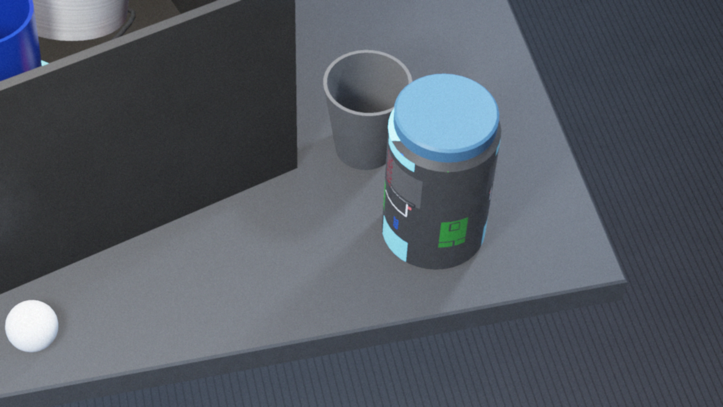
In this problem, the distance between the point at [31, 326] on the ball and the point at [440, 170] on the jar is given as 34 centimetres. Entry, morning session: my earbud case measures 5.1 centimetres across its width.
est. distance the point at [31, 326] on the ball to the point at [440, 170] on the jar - 34 centimetres.
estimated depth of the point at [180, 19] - 103 centimetres.
